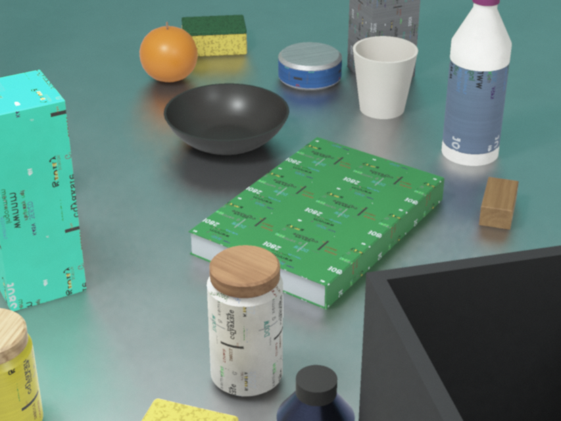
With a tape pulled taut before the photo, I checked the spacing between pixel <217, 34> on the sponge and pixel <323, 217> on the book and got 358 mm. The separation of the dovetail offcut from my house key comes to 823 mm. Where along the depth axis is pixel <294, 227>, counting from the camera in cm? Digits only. 84.5
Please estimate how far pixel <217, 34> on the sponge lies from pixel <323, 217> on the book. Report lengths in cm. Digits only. 35.8
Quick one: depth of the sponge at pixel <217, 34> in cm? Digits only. 114.5
